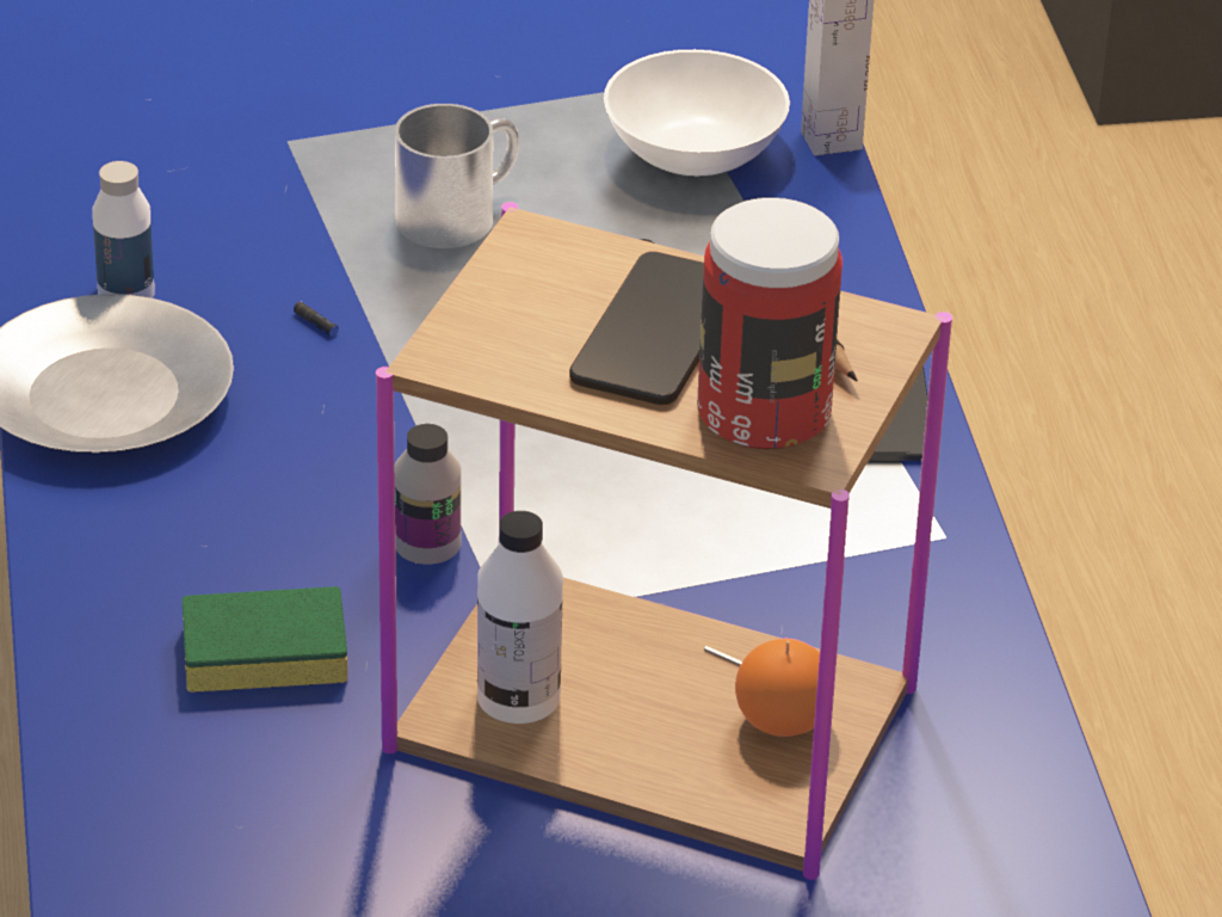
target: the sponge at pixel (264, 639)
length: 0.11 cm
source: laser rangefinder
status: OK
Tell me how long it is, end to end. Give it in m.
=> About 0.11m, going by the photo. Is 0.11 cm a typo?
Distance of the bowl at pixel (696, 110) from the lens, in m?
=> 3.42m.
